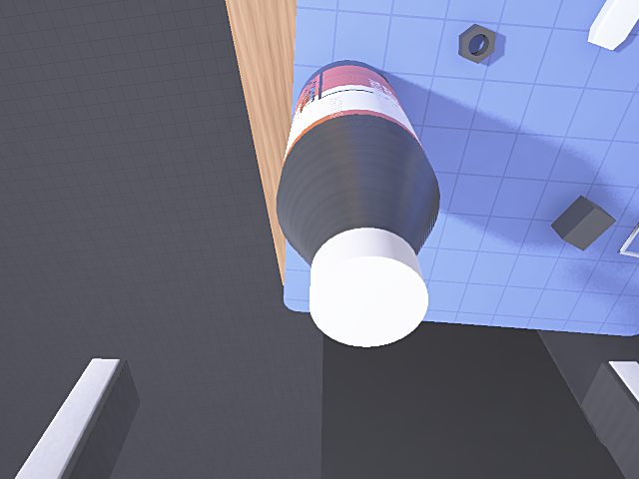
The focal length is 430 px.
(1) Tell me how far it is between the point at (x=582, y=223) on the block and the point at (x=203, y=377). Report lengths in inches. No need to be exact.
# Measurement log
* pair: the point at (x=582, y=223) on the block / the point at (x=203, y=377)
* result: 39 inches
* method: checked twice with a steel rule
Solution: 39 inches.
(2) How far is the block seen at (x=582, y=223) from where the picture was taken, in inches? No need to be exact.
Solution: 8 inches.
